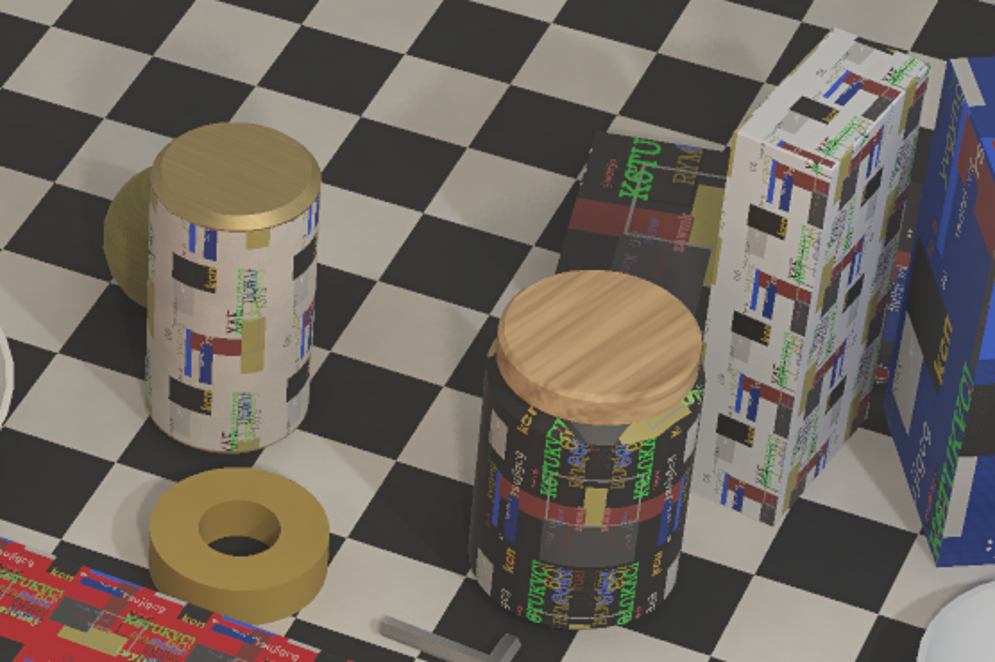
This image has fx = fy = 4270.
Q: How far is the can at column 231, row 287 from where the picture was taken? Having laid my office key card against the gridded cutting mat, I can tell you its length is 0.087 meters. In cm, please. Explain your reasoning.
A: Physical span ≈ 13.3 cm
Edge pixels: (226, 453), (238, 122)
Apparent span = √((238 − 226)² + (453 − 122)²) = 331 px
Distance from the camera = focal length × physical span / apparent span = 4270 × 13.3 / 331 = 171.6 cm
